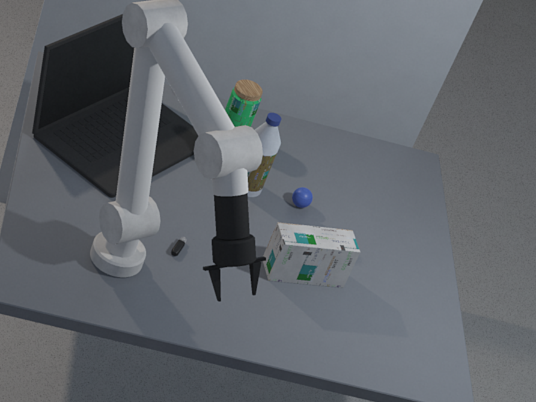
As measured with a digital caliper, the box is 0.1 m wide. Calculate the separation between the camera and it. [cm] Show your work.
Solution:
True size ≈ 10.0 cm, as given
Opposite edges: (308, 284), (314, 226)
Size in the image = √((314 - 308)² + (284 - 226)²) = 58 px
Focal length ≈ 1530 px
Distance from the camera = focal length × true size / size in the image = 1530 × 10.0 / 58 = 263.8 cm
